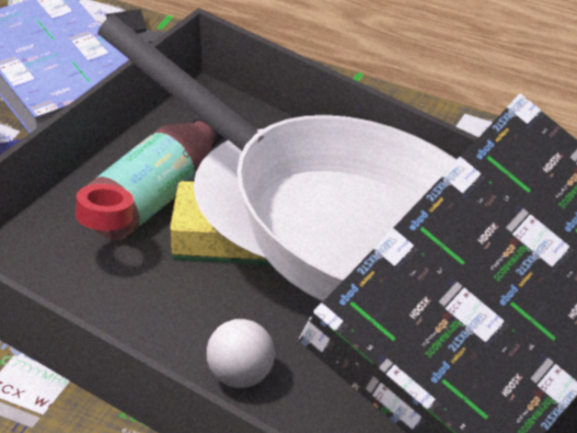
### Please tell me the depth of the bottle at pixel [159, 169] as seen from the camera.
202 centimetres

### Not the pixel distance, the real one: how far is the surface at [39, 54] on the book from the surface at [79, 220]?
29 centimetres

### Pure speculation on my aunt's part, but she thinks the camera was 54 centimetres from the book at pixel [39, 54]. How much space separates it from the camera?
219 centimetres

